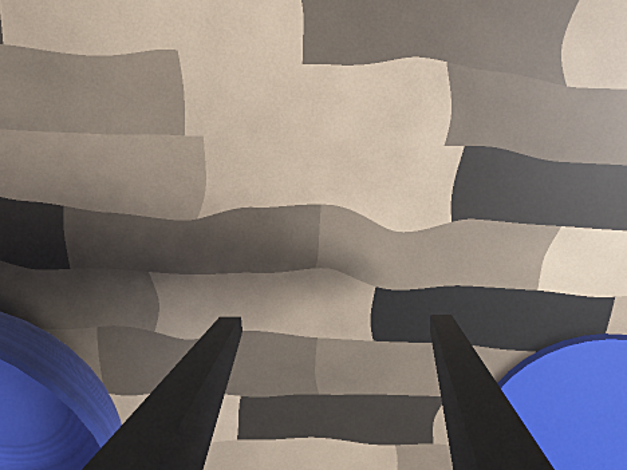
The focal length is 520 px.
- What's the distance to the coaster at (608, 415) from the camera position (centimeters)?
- 22.4 centimeters
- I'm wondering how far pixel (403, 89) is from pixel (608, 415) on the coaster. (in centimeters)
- 17 centimeters
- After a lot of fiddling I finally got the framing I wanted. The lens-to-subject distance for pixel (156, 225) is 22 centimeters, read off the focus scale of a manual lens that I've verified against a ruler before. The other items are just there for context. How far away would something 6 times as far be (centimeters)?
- 132 centimeters
